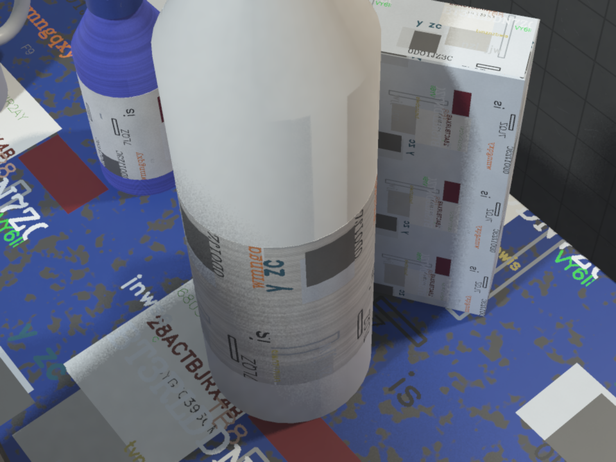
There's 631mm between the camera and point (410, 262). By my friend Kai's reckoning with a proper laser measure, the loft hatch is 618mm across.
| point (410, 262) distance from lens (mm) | 631 |
